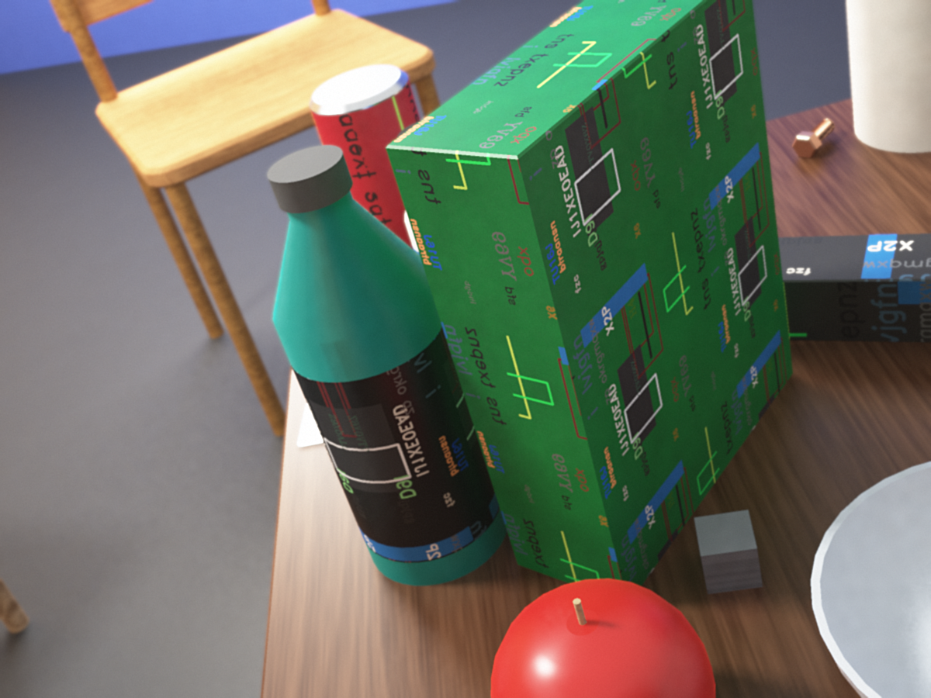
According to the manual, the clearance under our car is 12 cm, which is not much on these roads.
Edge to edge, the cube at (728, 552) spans 2.2 cm.
